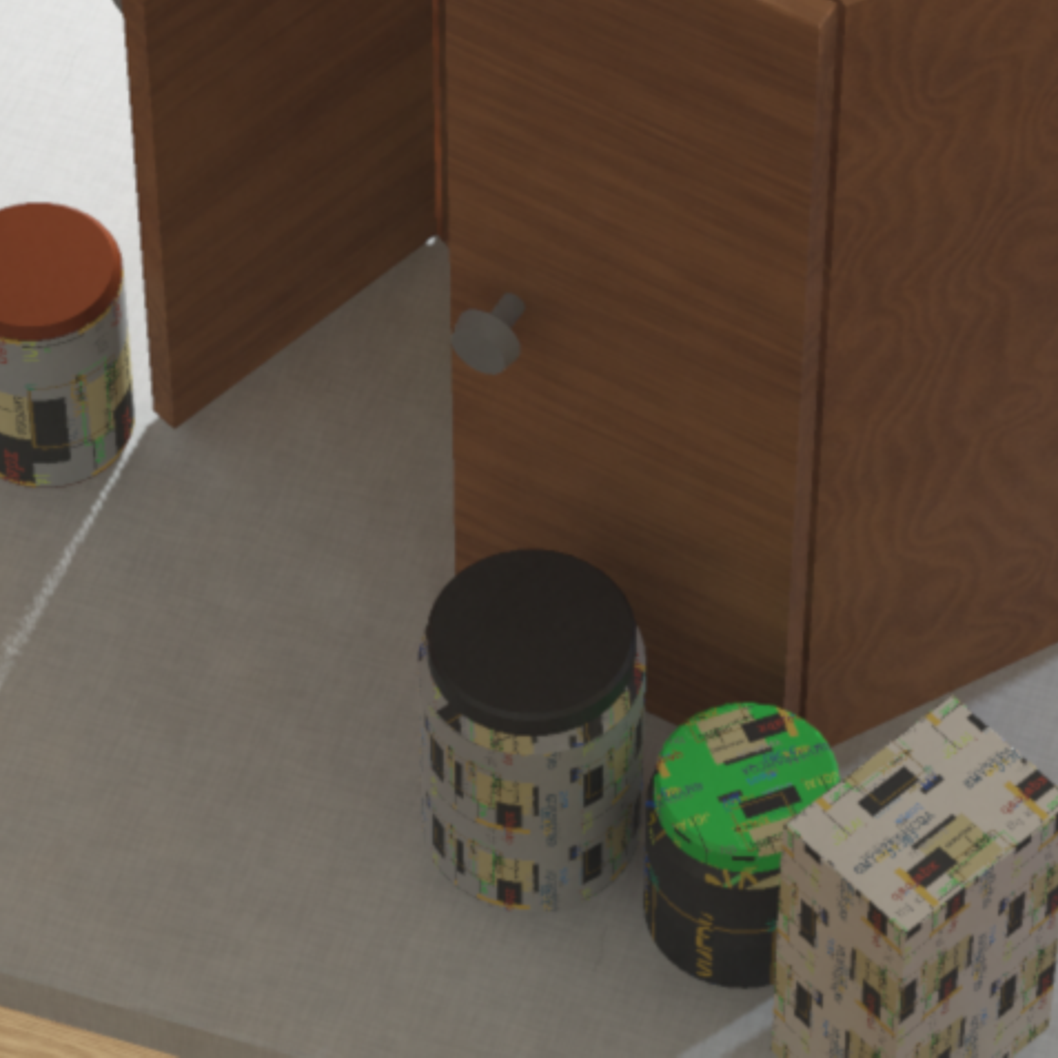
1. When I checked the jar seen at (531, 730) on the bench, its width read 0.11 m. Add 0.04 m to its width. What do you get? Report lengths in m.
0.15 m
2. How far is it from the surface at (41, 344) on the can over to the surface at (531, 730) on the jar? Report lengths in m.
0.37 m
